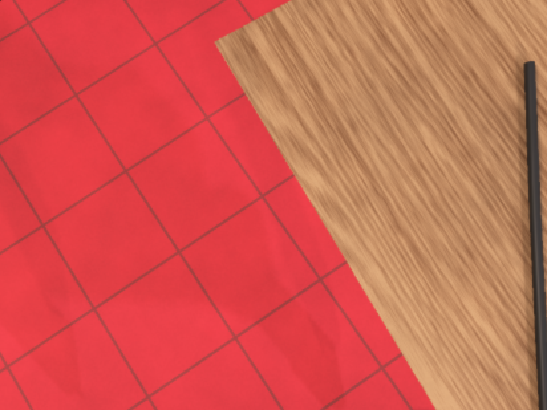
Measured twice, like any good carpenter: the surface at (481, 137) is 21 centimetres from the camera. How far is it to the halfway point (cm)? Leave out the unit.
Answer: 10.5
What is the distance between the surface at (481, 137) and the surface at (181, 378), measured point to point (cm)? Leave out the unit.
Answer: 16.2
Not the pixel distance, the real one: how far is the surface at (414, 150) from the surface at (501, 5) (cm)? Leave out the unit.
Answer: 7.8
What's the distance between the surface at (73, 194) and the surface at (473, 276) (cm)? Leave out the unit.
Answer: 17.1
